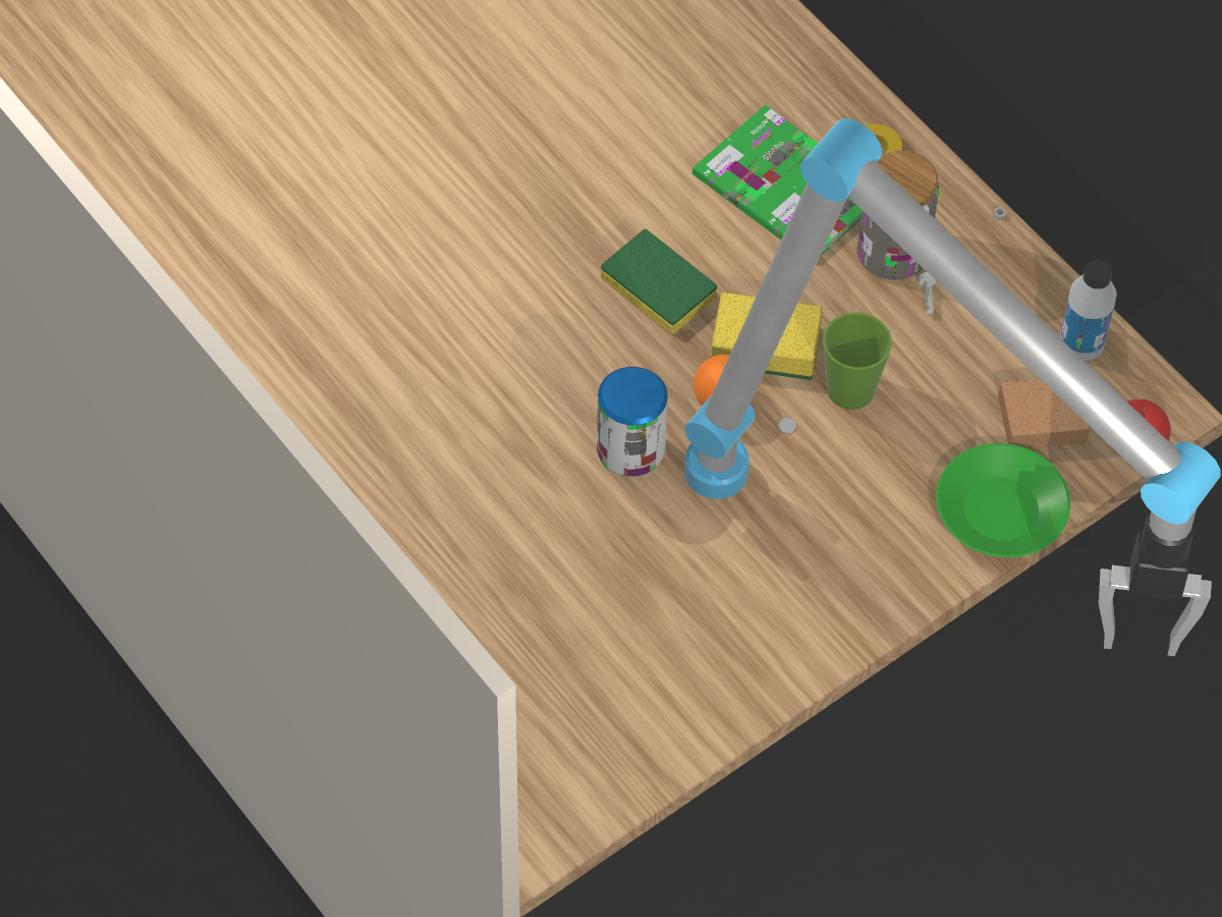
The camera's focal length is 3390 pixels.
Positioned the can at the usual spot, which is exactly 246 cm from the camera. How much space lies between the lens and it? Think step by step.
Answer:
Depth = 246.0 cm, as given
So the depth is 246.0 cm.
